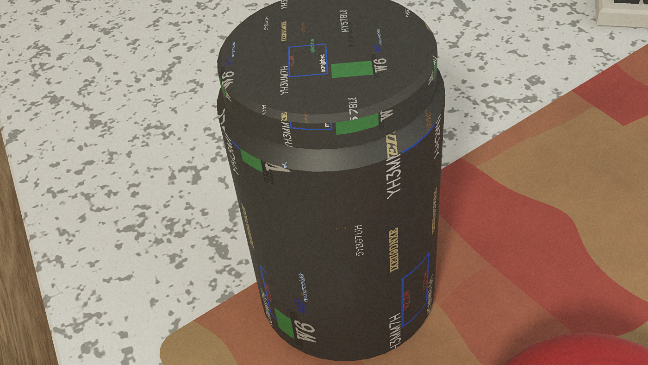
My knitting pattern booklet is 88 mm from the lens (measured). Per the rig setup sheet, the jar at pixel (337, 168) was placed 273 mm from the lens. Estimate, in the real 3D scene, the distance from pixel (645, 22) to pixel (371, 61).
369 mm
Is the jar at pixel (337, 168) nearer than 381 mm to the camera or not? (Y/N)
Y
